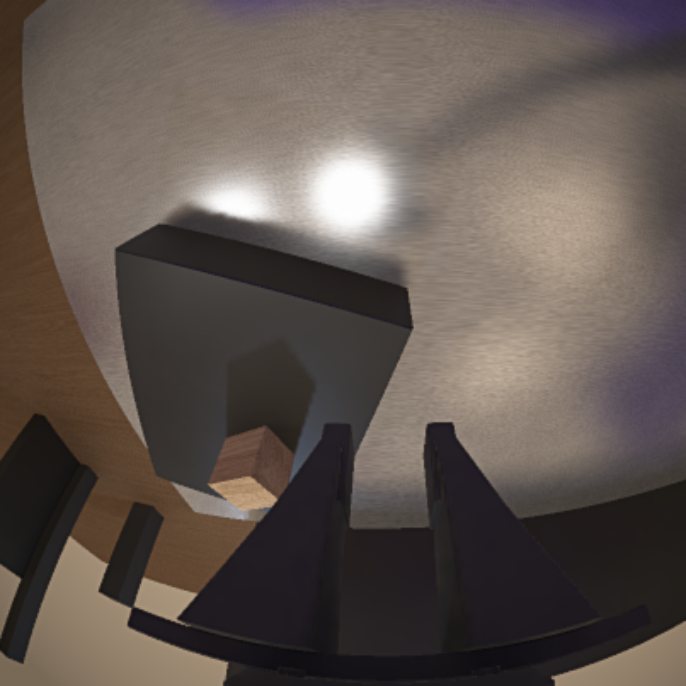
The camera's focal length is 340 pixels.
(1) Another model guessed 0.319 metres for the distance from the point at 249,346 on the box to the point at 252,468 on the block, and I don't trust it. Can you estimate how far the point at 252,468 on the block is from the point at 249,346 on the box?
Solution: about 0.073 metres
